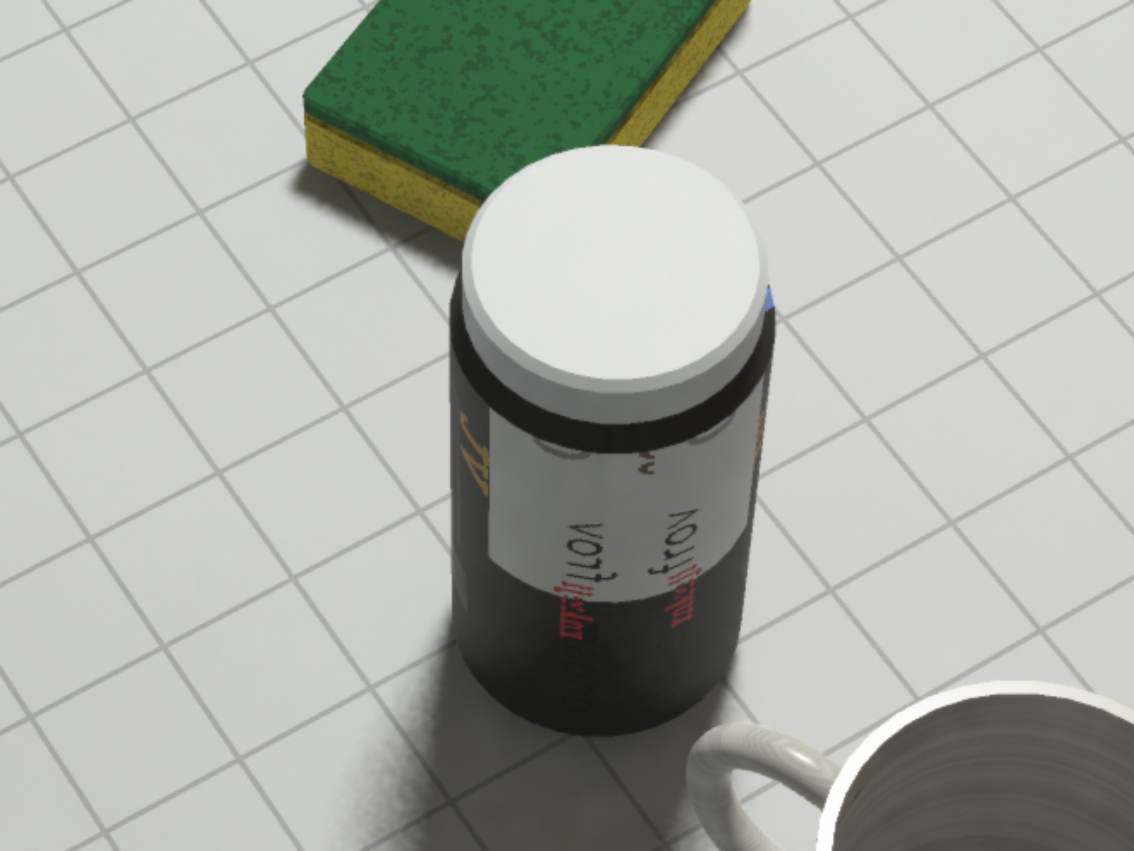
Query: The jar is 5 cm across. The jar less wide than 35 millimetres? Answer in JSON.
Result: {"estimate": false}
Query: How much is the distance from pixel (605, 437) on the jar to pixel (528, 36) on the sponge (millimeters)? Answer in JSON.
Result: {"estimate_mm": 162}
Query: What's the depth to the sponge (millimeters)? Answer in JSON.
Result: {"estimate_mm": 712}
